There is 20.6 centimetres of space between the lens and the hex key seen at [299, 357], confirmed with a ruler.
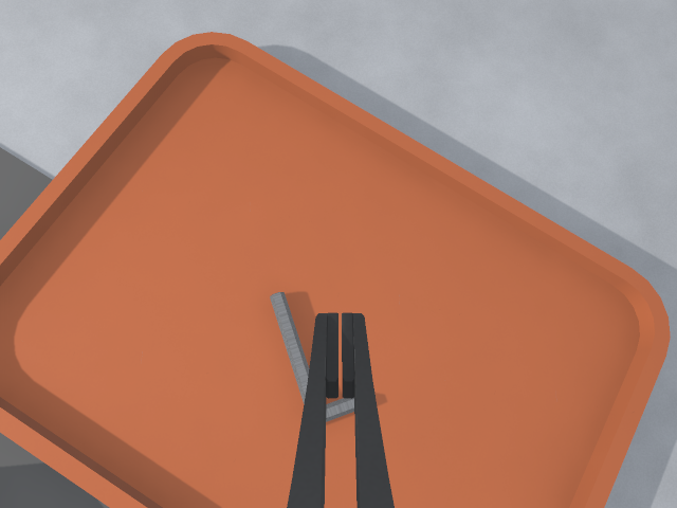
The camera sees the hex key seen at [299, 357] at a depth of 20.6 centimetres.
